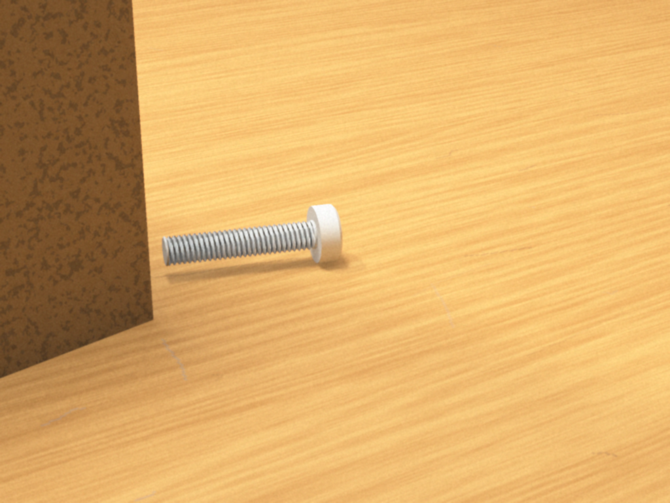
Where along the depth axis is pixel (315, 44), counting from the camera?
Approximately 61.3 cm.

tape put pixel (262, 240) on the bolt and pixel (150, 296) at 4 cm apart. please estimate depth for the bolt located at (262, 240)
Approximately 35.6 cm.

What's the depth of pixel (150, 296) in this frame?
Approximately 32.8 cm.

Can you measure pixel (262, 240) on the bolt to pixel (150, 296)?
4 cm.

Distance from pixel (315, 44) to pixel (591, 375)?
Approximately 33.6 cm.

